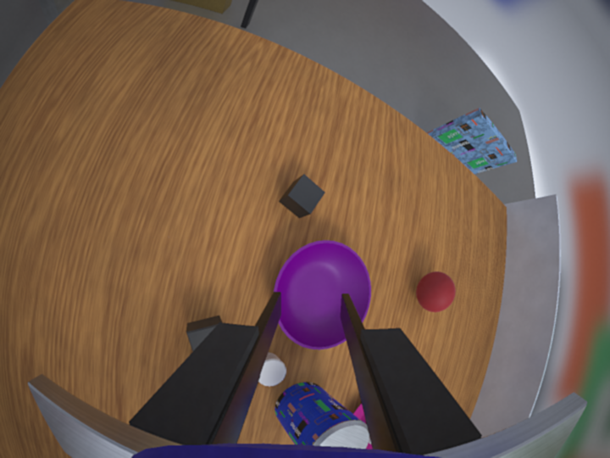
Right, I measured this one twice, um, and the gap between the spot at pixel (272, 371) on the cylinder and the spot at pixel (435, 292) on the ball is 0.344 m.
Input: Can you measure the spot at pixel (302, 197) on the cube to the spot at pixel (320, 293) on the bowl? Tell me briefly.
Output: It comes to 0.164 m.
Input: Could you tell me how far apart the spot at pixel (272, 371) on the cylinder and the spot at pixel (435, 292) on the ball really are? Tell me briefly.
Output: 0.344 m
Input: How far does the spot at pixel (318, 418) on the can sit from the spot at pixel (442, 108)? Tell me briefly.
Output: Straight line: 3.432 m.
